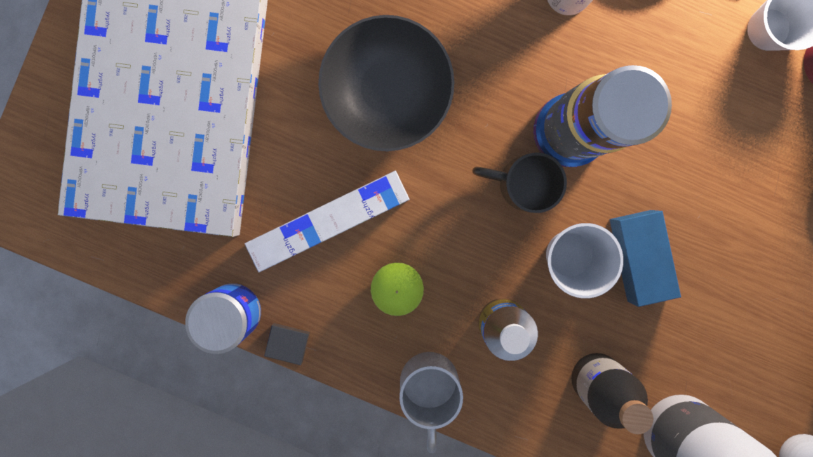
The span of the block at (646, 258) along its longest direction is 0.103 metres.
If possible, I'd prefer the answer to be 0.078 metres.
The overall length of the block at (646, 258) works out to 0.103 metres.
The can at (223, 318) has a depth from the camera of 1.17 metres.
